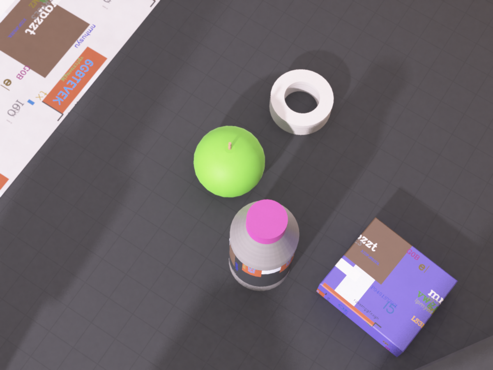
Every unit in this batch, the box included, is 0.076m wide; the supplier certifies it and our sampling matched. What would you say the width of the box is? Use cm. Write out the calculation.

Real span ≈ 7.6 cm (your figure)
Answer: 7.6 cm
